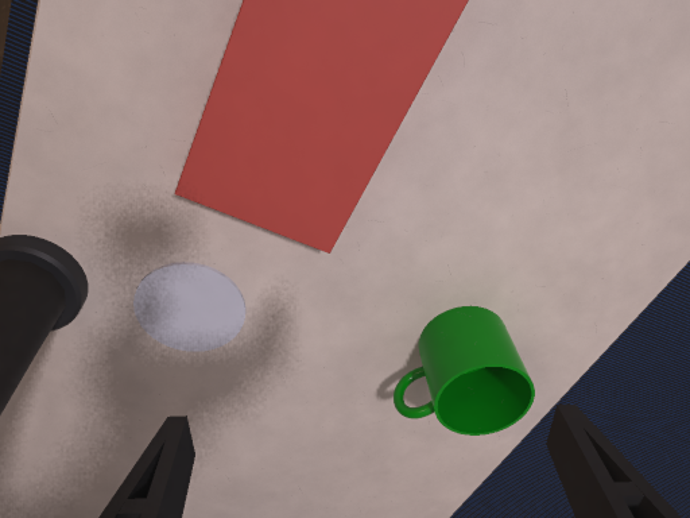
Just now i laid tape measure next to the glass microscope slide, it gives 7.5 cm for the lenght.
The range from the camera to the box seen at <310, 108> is 37 cm.
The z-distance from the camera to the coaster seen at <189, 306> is 48.8 cm.
